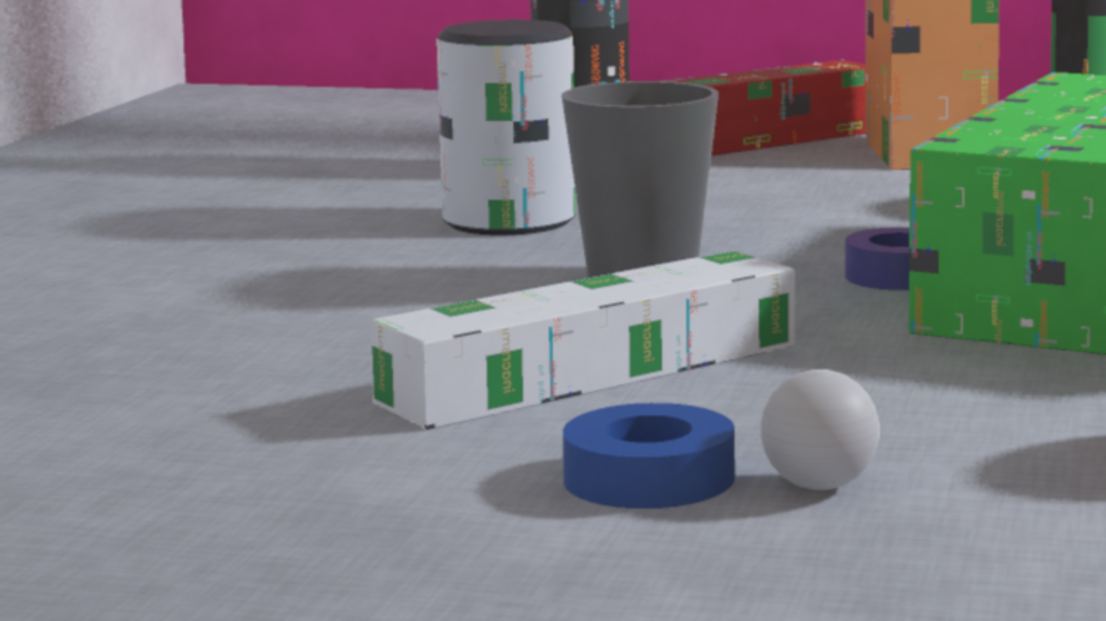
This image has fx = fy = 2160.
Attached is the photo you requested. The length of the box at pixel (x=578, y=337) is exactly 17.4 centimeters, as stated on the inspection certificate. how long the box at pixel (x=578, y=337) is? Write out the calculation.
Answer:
Physical span = 17.4 cm (from the question)
No estimate is needed, so the answer is 17.4 cm.
